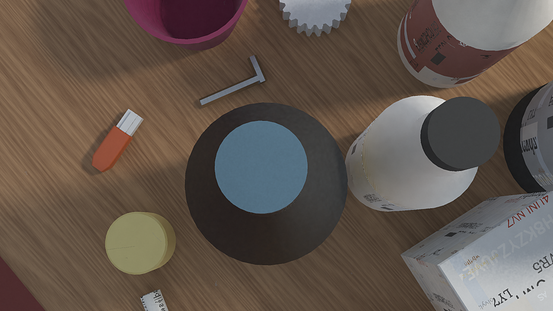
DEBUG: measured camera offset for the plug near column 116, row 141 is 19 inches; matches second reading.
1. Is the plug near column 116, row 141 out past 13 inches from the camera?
Yes
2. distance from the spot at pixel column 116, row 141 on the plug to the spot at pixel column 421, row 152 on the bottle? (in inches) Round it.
Around 9 inches
